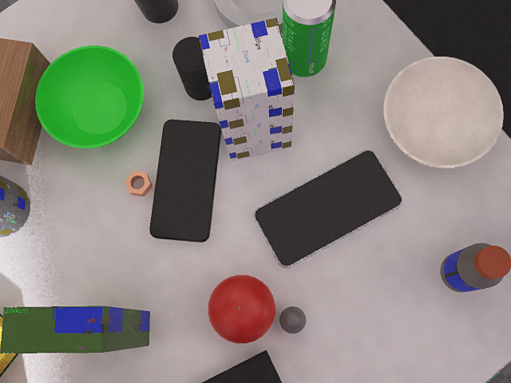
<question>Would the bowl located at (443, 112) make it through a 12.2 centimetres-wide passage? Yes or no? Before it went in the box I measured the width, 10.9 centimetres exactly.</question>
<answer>Yes</answer>
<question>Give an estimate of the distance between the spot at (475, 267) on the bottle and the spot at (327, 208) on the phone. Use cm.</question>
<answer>The vector from the spot at (475, 267) on the bottle to the spot at (327, 208) on the phone has a length of 14.8 centimetres.</answer>
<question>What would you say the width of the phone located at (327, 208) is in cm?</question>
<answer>Edge to edge, the phone located at (327, 208) spans 6.5 centimetres.</answer>
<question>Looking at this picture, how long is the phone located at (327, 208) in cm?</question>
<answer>The longest visible dimension of the phone located at (327, 208) is 13.4 centimetres.</answer>
